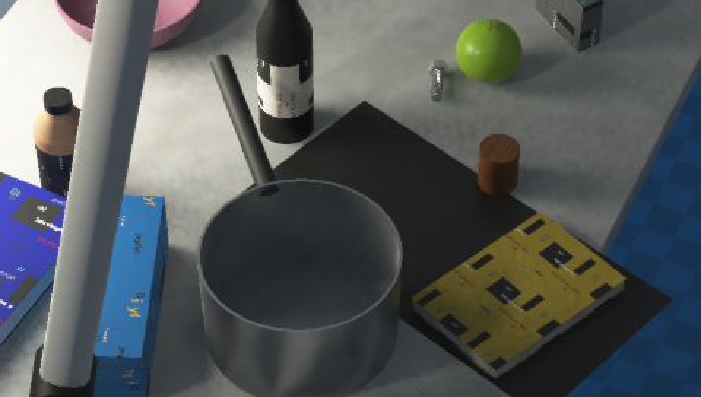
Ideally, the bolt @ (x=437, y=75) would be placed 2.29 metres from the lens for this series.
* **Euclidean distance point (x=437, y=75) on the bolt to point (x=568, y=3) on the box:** 0.17 metres
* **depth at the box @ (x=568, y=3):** 2.5 metres
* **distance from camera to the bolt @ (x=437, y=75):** 2.47 metres
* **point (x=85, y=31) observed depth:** 2.46 metres
